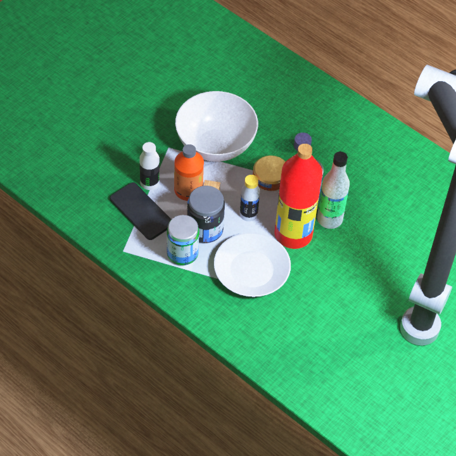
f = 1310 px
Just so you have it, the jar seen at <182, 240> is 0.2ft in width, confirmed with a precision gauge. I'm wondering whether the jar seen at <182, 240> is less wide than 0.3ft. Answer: yes
